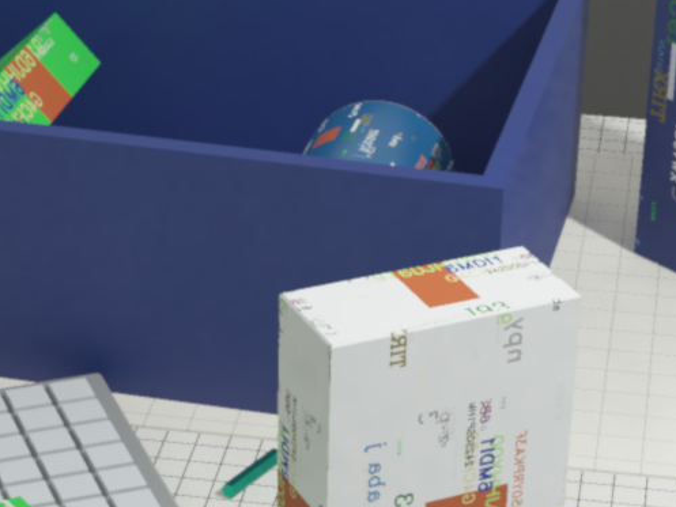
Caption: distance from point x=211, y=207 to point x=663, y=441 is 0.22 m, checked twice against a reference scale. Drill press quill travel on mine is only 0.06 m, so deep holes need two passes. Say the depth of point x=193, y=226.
1.07 m.
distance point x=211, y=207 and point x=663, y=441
0.22 m.
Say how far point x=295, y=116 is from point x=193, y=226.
0.26 m.
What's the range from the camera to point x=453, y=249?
1.05 m.
